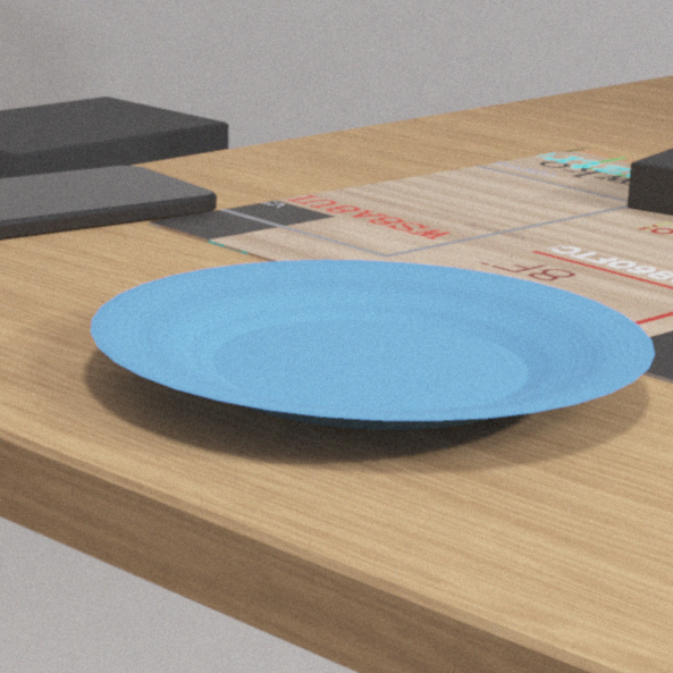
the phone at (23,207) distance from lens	850mm
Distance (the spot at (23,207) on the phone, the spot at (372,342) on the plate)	222mm
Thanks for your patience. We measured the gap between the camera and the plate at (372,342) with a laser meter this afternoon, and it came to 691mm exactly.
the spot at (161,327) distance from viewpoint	673mm
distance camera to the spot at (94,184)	899mm
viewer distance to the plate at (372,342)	691mm
